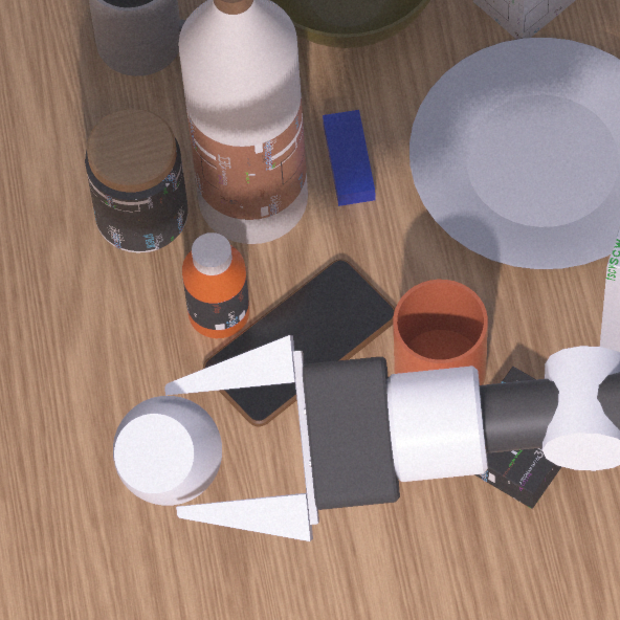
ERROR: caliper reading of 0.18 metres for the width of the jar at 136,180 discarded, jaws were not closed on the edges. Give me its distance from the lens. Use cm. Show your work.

True span ≈ 7.2 cm
Opposite edges: (90, 189), (182, 172)
Apparent span = √((182 - 90)² + (189 - 172)²) = 94 px
Focal length ≈ 3400 px
Distance = focal length · true span / apparent span = 3400 · 7.2 / 94 = 260.4 cm
